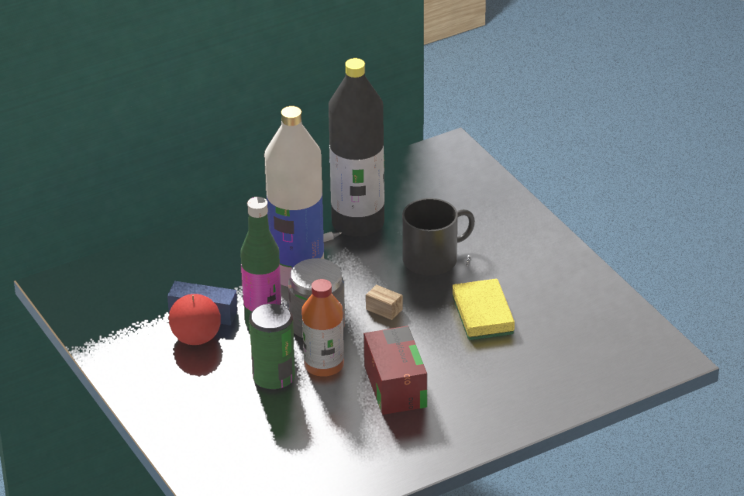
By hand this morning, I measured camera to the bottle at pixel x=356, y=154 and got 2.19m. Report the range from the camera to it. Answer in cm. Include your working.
Depth: about 219.0 cm (from the question)
No estimate is needed, so the answer is 219.0 cm.
